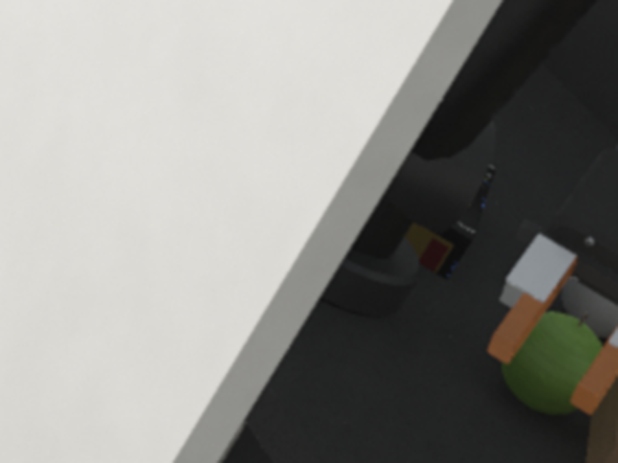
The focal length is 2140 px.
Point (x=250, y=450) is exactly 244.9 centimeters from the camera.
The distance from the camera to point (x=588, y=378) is 107.5 centimeters.
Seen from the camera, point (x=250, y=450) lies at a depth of 244.9 centimeters.
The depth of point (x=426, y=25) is 70.1 centimeters.
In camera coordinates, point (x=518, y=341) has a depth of 108.4 centimeters.
